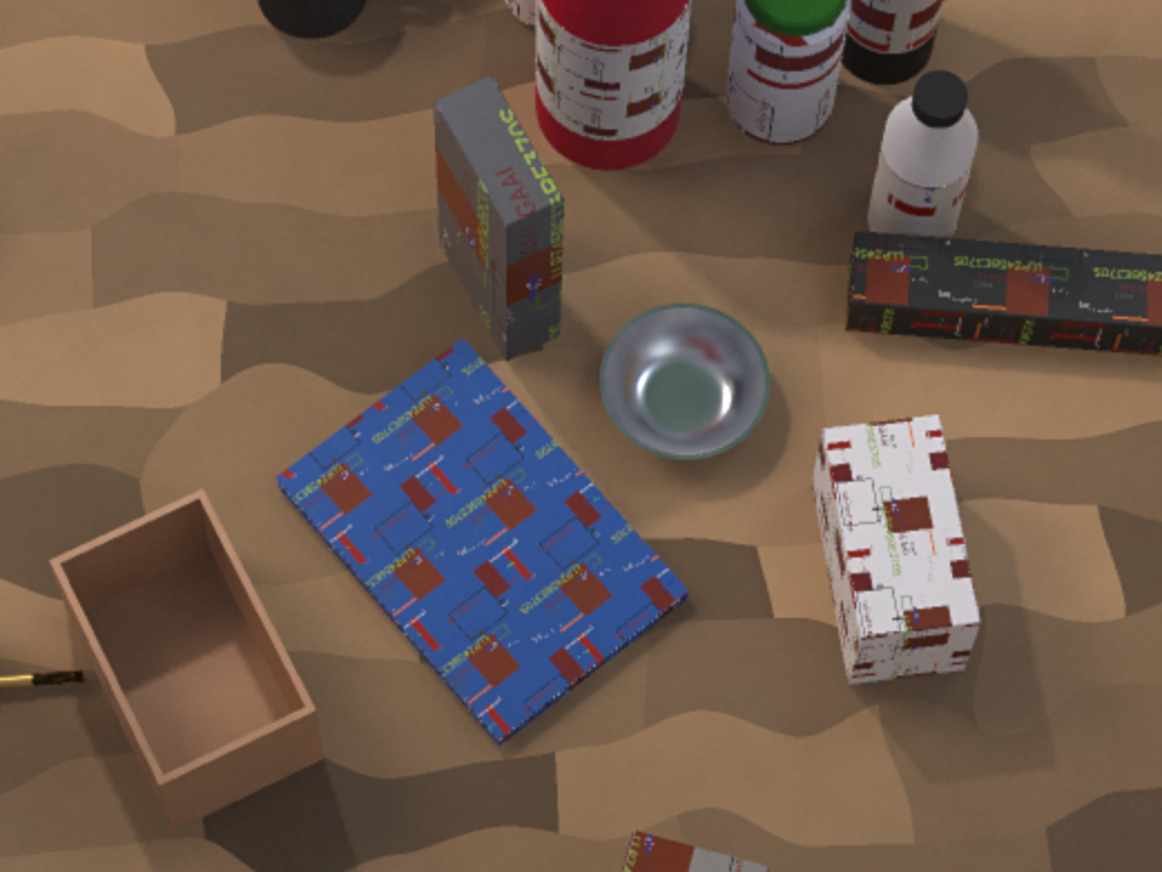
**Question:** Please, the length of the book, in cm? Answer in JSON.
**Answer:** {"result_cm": 20}

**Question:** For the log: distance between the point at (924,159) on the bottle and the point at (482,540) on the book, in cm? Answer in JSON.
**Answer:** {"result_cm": 33}

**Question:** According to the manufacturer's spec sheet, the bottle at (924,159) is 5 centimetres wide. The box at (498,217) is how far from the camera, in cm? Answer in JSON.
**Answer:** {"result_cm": 192}

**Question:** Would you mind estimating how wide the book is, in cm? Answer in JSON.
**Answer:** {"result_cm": 14}

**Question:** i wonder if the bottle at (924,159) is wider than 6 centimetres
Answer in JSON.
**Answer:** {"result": false}

